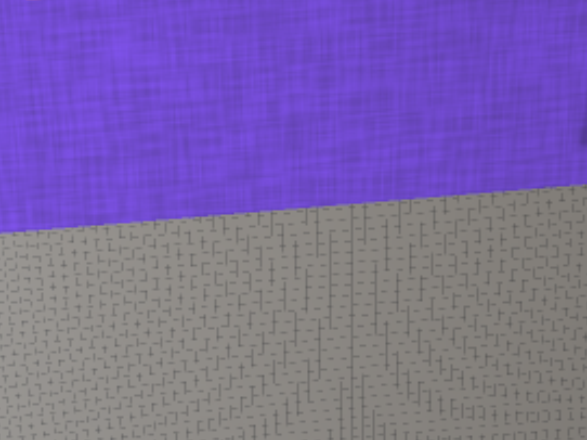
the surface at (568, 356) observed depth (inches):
62
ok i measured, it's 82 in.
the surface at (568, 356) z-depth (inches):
82
